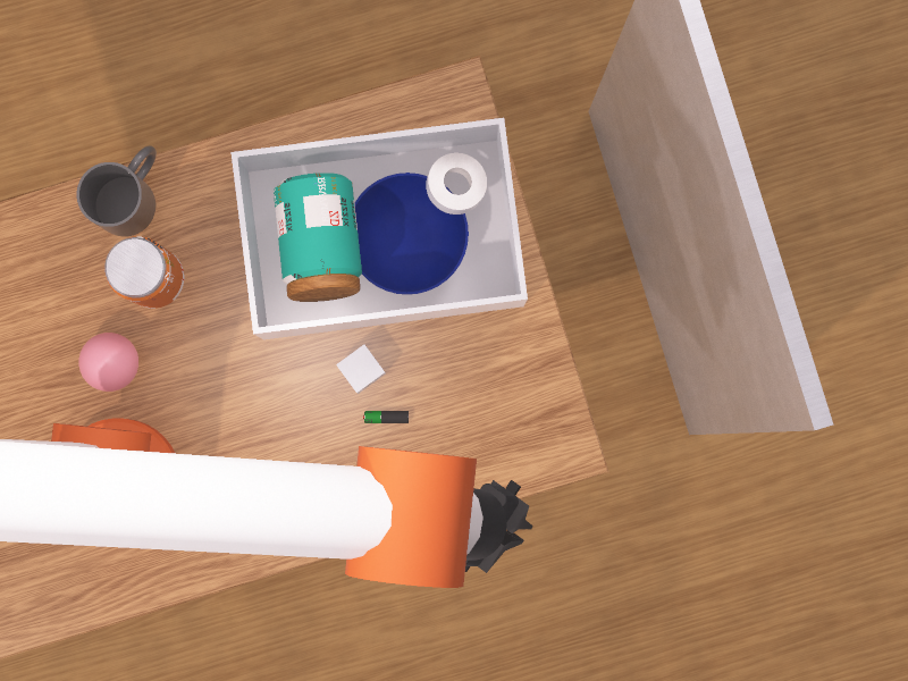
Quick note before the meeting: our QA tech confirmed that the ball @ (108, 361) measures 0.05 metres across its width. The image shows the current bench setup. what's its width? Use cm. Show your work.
True size = 5.0 cm (given)
So the width is 5.0 cm.
